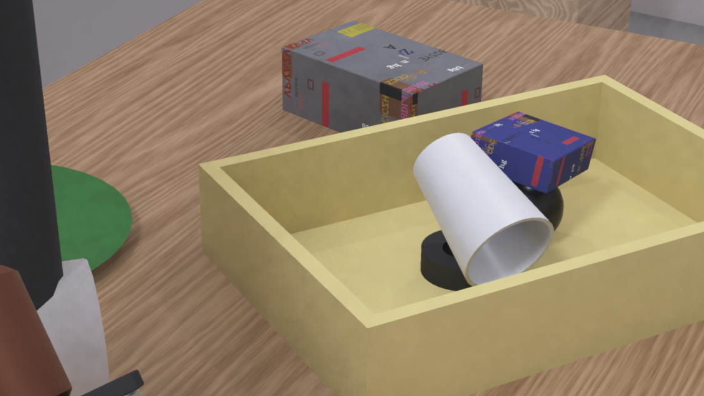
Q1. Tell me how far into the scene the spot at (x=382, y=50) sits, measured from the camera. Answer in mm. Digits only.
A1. 1341

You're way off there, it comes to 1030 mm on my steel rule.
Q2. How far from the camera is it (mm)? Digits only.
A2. 1030

